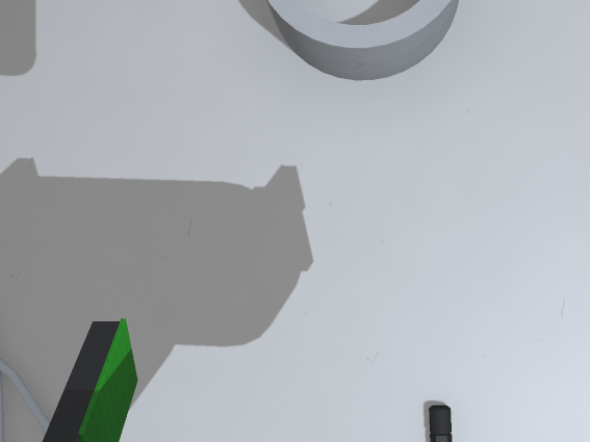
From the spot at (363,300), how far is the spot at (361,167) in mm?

65

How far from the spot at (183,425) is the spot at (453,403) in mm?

131

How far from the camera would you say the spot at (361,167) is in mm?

350

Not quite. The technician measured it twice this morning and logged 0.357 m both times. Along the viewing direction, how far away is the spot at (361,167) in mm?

357

